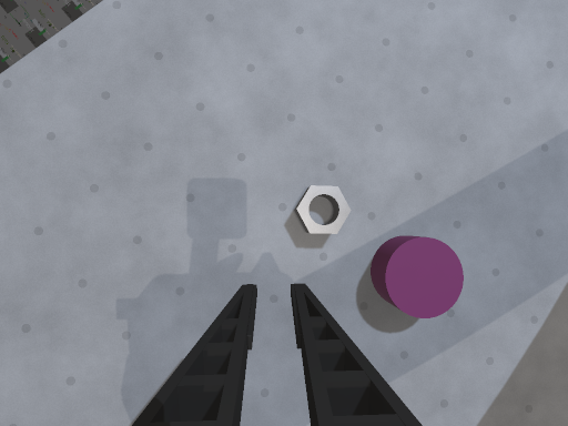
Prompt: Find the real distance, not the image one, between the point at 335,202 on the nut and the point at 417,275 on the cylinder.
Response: 7.1cm.

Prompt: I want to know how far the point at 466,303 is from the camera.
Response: 22.6cm.

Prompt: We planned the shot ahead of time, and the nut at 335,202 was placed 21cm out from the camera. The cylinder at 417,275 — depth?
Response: 19.7cm.

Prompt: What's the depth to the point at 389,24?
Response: 23cm.

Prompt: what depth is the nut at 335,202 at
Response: 21cm.

